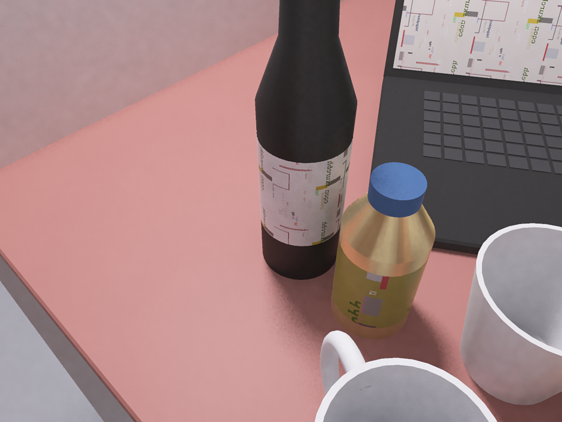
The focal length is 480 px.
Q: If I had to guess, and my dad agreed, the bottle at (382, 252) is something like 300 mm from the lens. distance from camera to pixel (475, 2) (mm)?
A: 492
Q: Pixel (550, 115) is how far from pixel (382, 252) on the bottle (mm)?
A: 329
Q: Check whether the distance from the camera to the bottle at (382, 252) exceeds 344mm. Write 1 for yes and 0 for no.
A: 0
